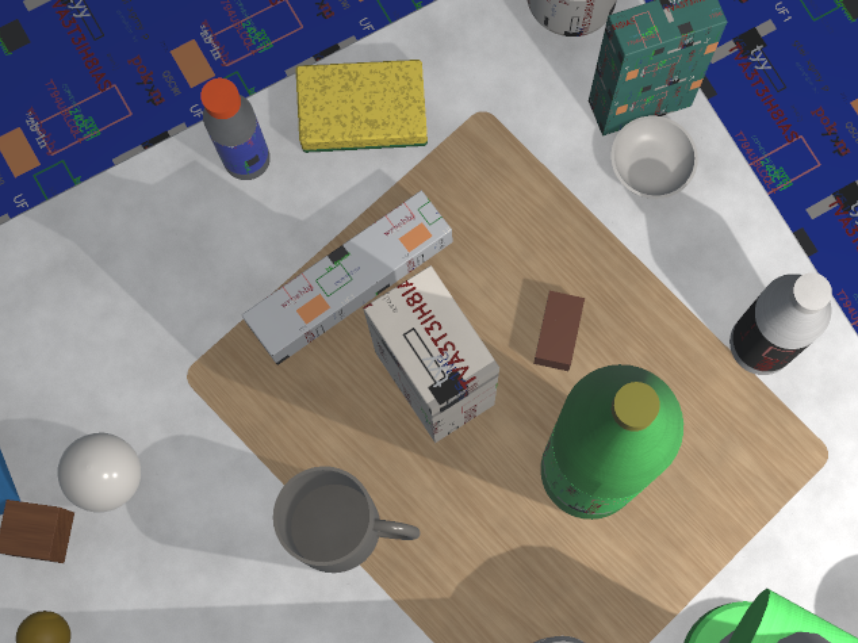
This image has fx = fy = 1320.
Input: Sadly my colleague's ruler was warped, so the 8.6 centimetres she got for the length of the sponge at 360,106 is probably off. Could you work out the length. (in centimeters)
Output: 11.3 centimetres
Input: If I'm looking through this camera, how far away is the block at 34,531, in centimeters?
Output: 108.1 centimetres
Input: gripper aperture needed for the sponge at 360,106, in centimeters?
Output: 8 centimetres
